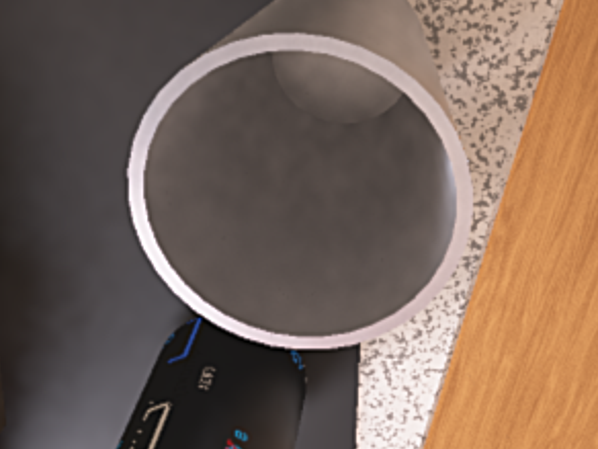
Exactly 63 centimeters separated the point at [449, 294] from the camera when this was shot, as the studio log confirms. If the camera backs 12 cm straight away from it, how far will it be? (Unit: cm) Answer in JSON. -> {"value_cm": 75}
